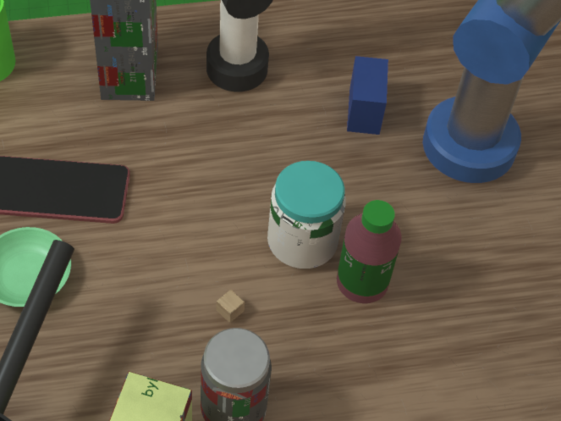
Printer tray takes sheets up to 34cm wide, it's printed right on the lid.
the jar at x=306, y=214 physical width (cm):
7
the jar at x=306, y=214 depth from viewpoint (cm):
106
